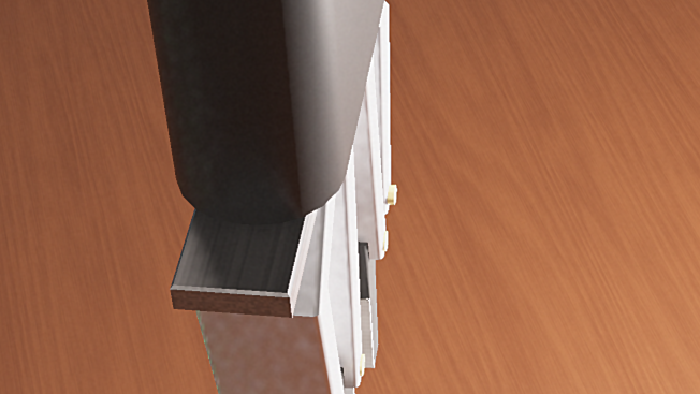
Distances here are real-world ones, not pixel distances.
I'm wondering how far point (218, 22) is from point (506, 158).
approx. 29.1 in
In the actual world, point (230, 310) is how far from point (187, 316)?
approx. 25 in
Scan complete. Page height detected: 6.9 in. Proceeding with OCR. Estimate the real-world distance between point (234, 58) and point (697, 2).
approx. 34.1 in
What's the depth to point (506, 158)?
approx. 39.4 in
